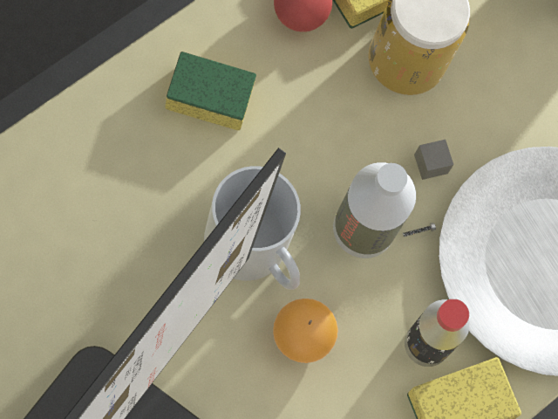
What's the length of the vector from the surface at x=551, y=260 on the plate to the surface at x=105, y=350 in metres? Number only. 0.49
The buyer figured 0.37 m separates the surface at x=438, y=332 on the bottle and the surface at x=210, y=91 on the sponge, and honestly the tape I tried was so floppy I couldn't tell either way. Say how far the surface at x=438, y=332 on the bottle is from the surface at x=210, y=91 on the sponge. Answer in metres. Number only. 0.36
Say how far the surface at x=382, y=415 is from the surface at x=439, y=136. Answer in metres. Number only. 0.32
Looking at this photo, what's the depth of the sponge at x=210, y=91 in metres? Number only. 1.72
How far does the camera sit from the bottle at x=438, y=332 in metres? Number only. 1.59
